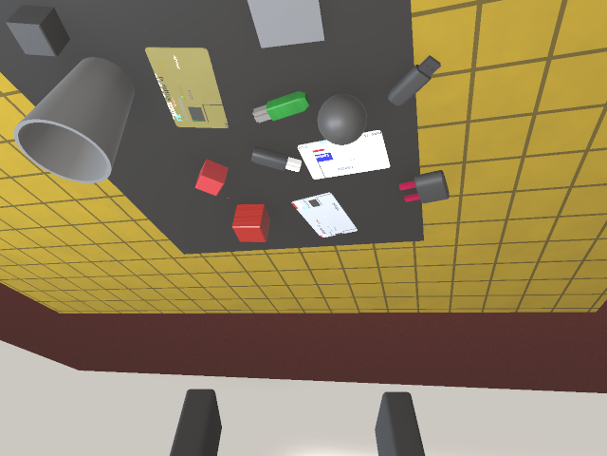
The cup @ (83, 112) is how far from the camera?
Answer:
about 0.303 m
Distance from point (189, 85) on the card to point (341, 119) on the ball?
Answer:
about 0.143 m
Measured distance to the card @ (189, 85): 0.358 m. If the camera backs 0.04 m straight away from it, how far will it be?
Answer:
0.398 m
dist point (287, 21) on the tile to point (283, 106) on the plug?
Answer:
about 0.075 m
